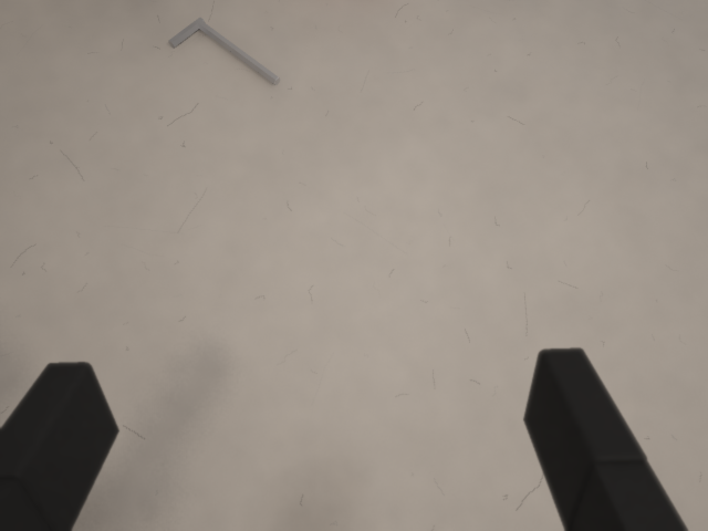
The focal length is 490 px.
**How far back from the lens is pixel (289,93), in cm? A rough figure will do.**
Roughly 35 cm

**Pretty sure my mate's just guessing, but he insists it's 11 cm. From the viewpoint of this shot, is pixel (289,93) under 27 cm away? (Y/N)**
N

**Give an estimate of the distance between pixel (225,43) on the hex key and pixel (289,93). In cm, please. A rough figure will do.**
Roughly 6 cm

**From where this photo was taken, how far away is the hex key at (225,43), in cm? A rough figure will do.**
Roughly 35 cm

